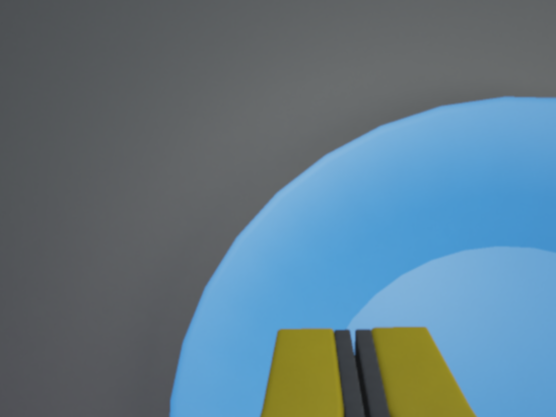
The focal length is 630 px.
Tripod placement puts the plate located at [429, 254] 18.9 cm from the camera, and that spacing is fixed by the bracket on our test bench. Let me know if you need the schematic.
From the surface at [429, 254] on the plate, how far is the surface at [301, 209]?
Straight line: 4.1 cm.

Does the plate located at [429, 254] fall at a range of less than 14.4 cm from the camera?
No

